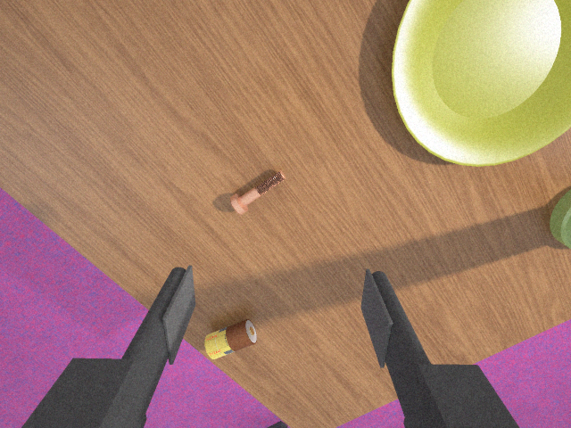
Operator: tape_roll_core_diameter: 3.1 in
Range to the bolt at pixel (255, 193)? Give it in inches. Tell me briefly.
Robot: Around 13.8 in.
